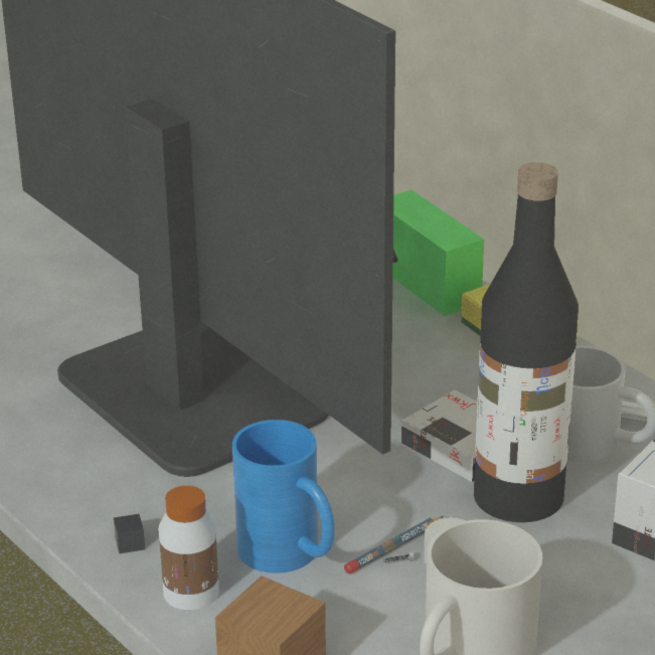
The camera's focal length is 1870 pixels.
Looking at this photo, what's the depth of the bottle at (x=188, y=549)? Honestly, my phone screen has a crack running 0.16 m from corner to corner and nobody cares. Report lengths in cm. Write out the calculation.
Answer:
Real span ~ 4.2 cm
Edges: (160, 549), (216, 545)
Apparent span = sqrt((216 - 160)**2 + (549 - 545)**2) = 56 px
Distance = focal length * real span / apparent span = 1870 * 4.2 / 56 = 140.2 cm
